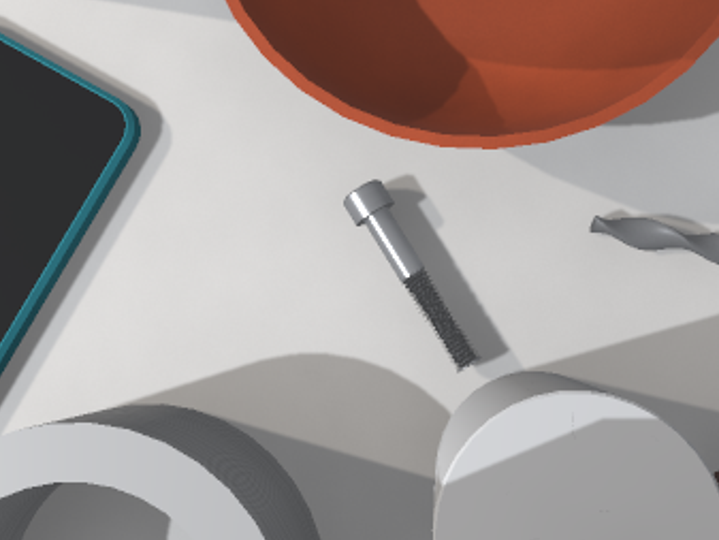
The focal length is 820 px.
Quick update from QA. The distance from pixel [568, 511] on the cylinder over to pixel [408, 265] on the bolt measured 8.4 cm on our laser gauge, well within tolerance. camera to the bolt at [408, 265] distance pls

21.3 cm

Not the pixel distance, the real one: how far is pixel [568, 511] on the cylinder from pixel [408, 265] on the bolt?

8.4 cm

